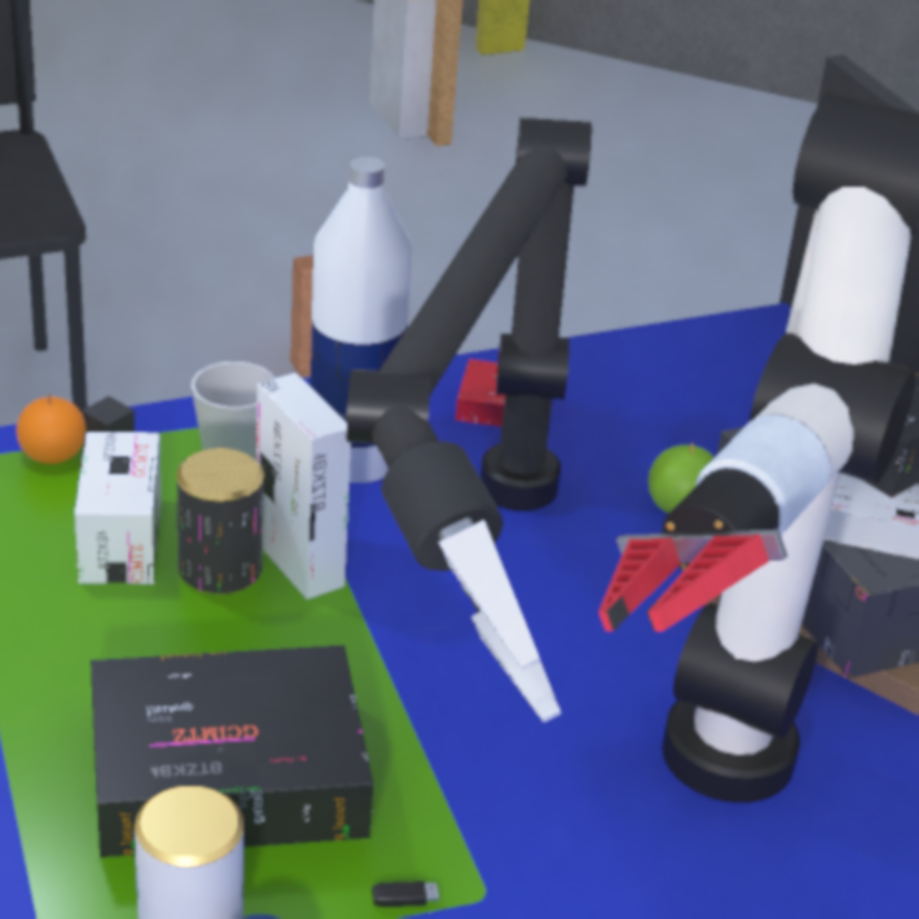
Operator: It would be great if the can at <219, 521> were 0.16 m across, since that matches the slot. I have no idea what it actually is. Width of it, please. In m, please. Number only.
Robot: 0.07
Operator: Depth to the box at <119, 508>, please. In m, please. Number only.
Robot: 1.66
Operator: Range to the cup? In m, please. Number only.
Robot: 1.86
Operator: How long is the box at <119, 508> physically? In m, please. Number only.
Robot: 0.14
